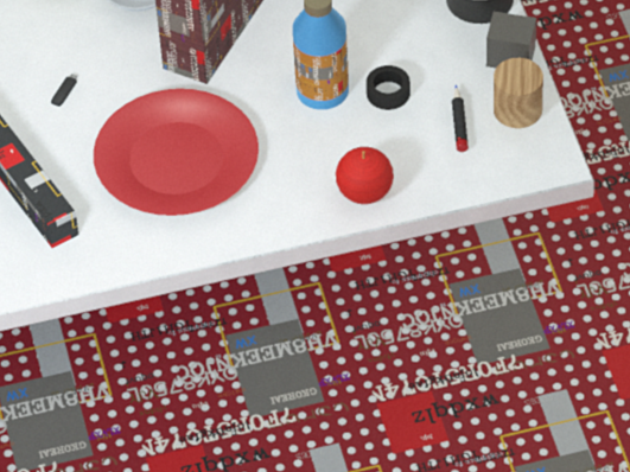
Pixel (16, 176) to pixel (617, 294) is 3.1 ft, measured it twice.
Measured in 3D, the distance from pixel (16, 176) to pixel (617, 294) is 3.1 ft.
